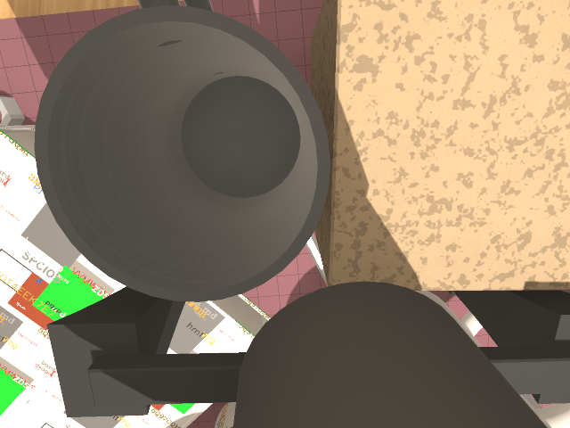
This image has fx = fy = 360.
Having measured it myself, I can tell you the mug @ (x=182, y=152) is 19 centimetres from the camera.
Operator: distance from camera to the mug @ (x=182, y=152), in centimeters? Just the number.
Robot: 19
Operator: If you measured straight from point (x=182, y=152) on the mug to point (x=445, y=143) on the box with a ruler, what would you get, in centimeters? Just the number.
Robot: 13.7
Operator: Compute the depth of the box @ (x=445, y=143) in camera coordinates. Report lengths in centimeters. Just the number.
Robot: 9.5
